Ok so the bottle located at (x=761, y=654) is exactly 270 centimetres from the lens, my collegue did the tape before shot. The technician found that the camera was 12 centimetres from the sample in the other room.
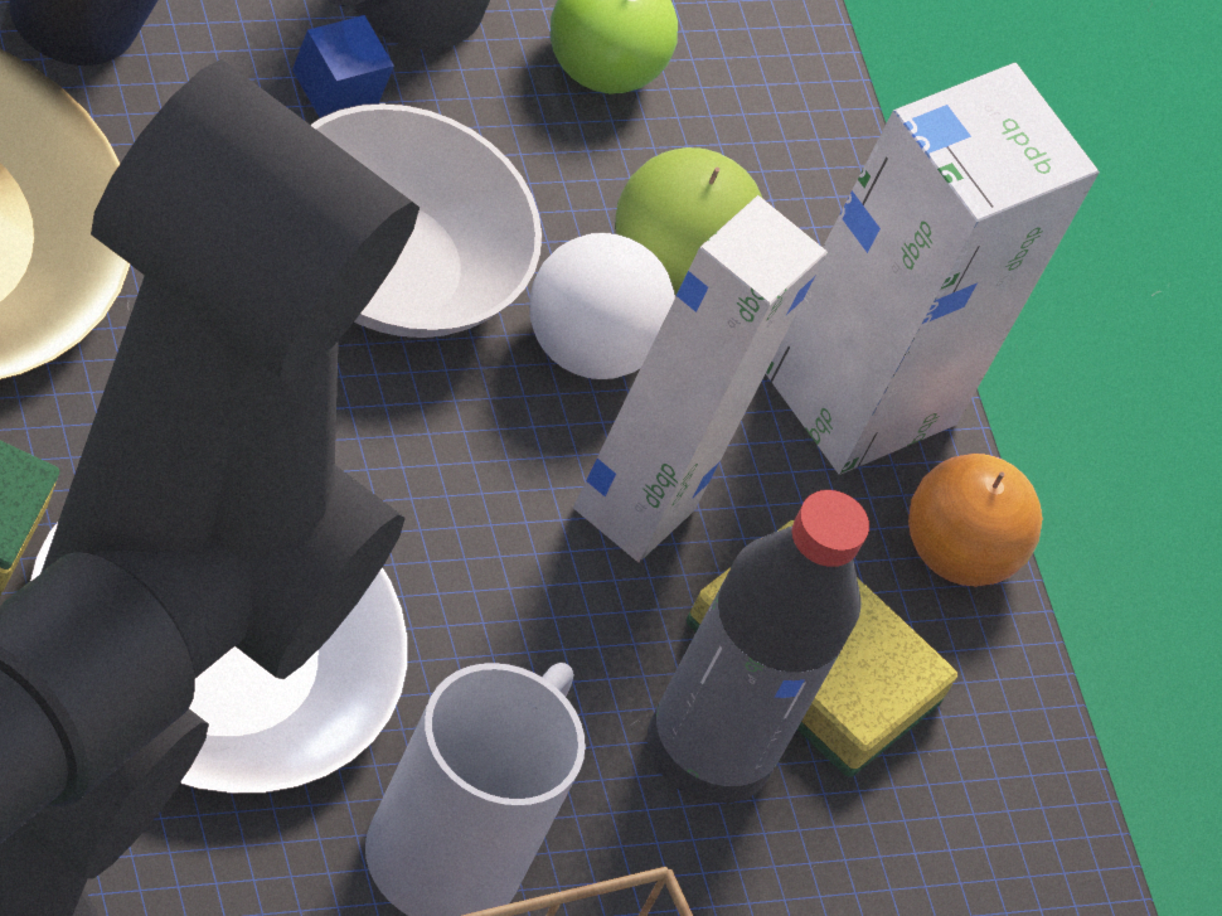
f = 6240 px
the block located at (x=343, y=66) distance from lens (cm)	294
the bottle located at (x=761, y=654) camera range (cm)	270
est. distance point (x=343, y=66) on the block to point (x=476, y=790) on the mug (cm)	45
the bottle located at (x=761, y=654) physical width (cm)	6
